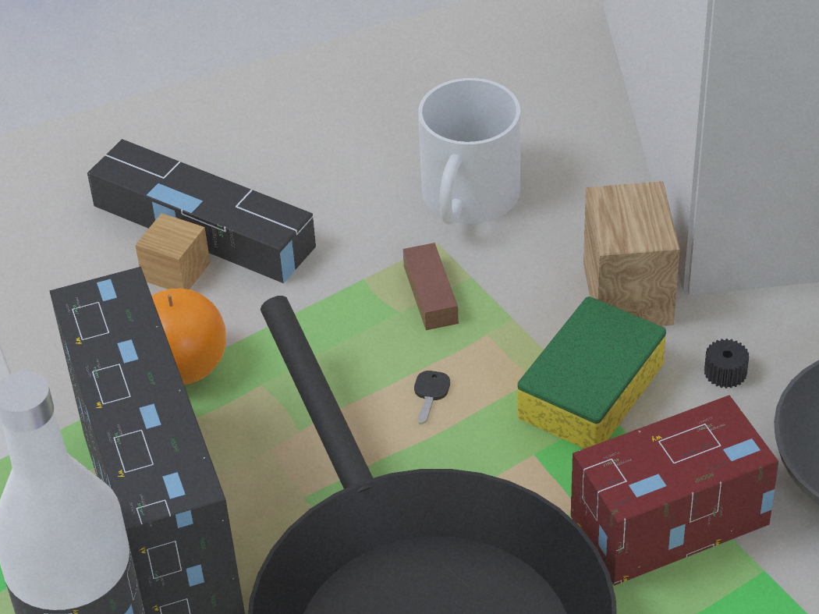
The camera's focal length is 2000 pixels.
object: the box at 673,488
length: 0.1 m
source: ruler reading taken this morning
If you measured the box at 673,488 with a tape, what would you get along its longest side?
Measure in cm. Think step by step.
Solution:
Actual span ≈ 10.0 cm, as given
Answer: 10.0 cm
